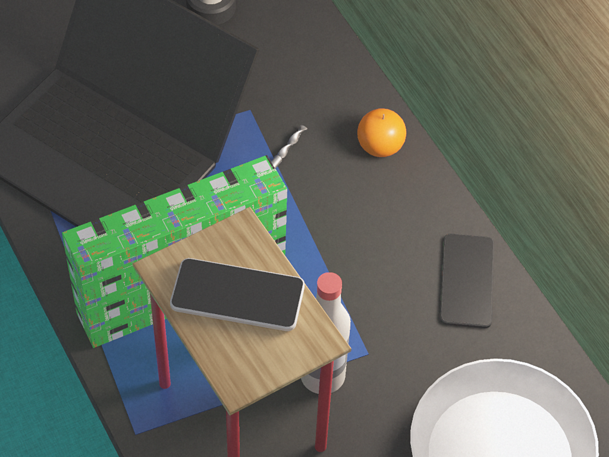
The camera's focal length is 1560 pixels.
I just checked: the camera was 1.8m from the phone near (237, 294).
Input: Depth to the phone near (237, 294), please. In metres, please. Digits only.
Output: 1.8
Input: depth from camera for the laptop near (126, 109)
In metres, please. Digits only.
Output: 2.3
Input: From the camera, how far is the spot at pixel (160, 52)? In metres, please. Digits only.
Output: 2.2
